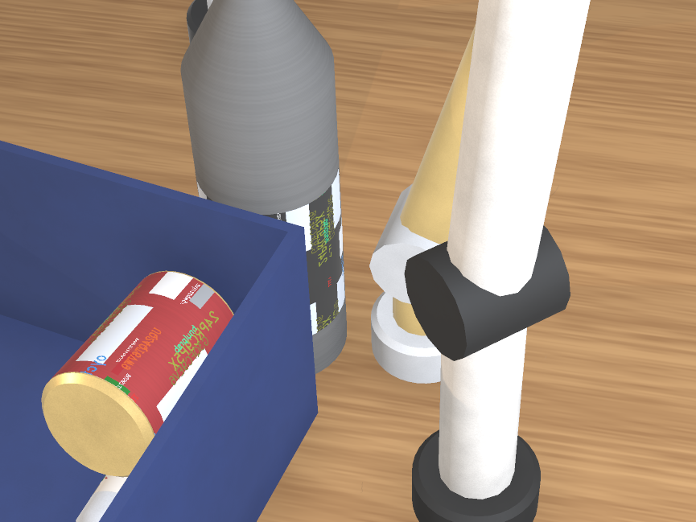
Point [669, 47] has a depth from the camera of 119.3 cm.
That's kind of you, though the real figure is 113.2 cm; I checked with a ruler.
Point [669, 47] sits 113.2 cm from the camera.
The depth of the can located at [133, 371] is 74.4 cm.
